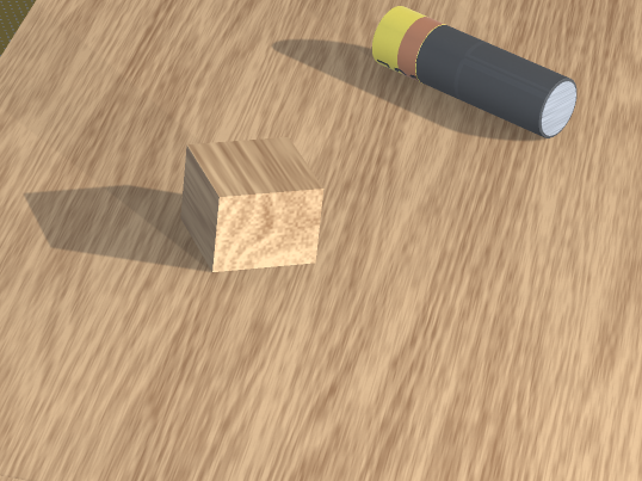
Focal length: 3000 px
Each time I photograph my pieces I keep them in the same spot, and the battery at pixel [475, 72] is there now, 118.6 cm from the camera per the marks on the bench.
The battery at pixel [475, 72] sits 118.6 cm from the camera.
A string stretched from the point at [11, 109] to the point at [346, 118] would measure 13.2 cm.
